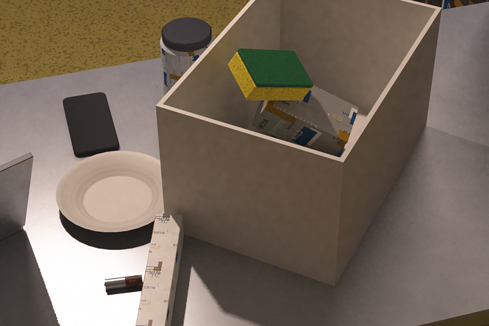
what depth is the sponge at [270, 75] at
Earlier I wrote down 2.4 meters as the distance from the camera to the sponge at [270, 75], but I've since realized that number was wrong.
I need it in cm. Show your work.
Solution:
Real span ≈ 10.8 cm
Edges: (232, 74), (307, 74)
Apparent span = 307 - 232 = 75 px
Focal length ≈ 1050 px
Depth = focal length * real span / apparent span = 1050 * 10.8 / 75 = 151.2 cm
